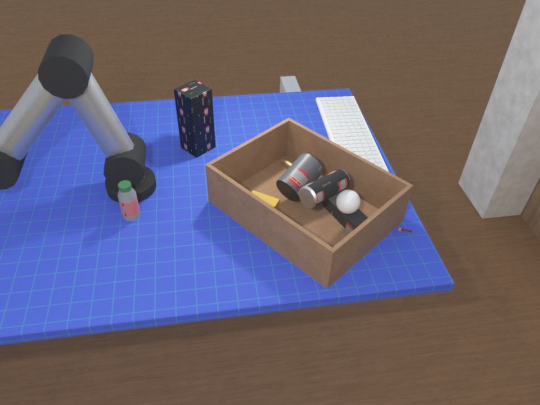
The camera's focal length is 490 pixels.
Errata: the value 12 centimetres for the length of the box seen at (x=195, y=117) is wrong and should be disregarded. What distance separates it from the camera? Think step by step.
True size ≈ 20.8 cm
Opposite edges: (191, 81), (200, 155)
Size in the image = √((200 - 191)² + (155 - 81)²) = 75 px
Depth = focal length × true size / size in the image = 490 × 20.8 / 75 = 135.9 cm
